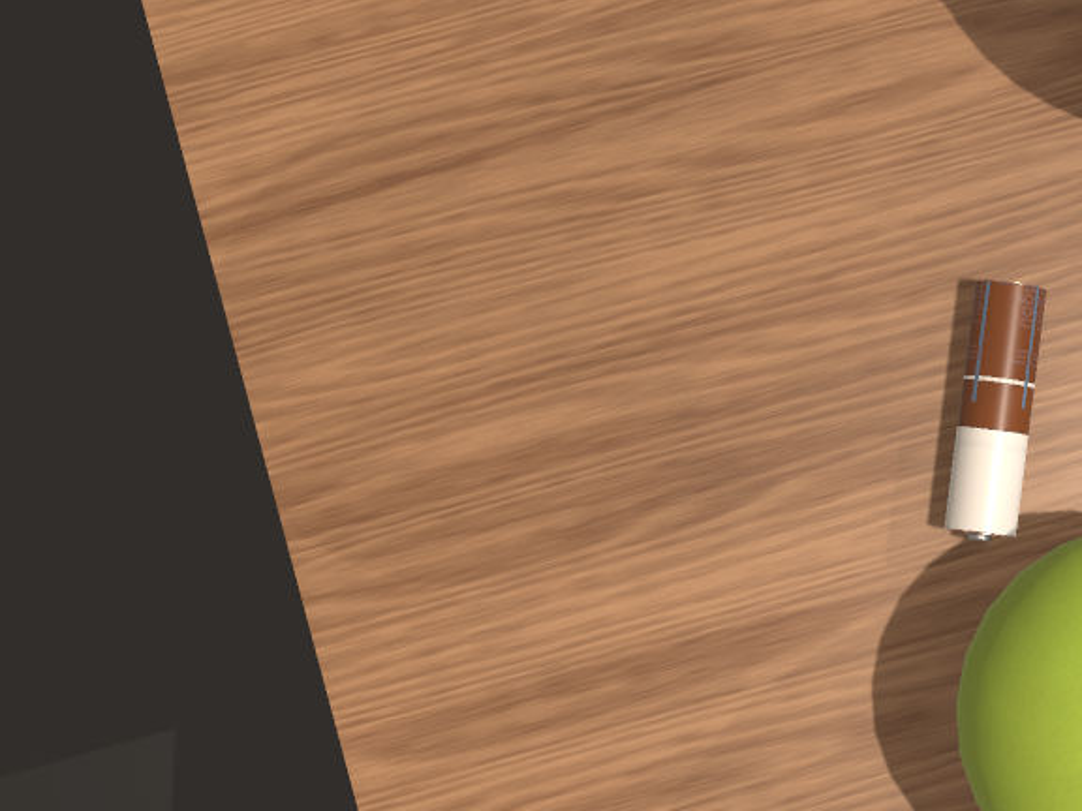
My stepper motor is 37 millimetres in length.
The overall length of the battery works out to 51 millimetres.
